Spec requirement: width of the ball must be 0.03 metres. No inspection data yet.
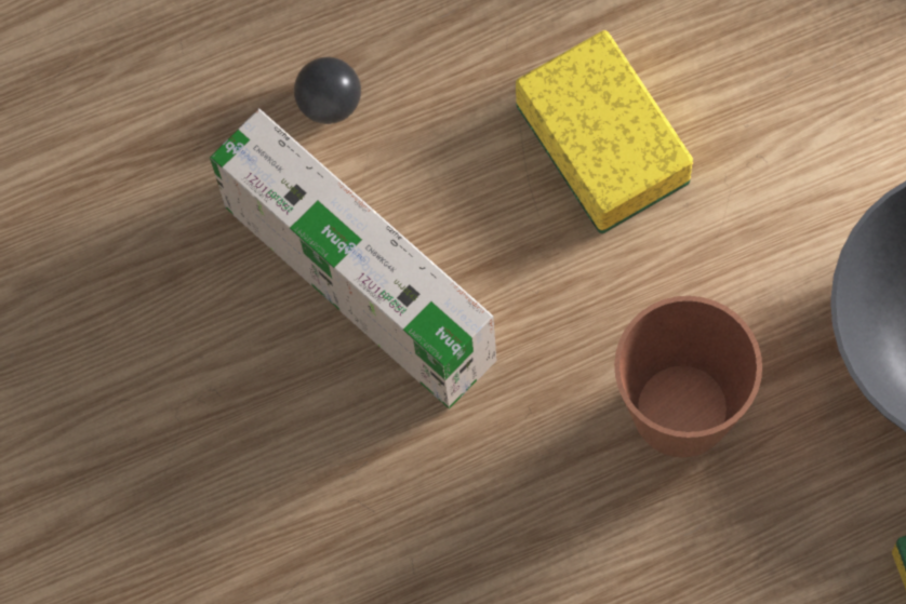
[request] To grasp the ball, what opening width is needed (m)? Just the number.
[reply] 0.04
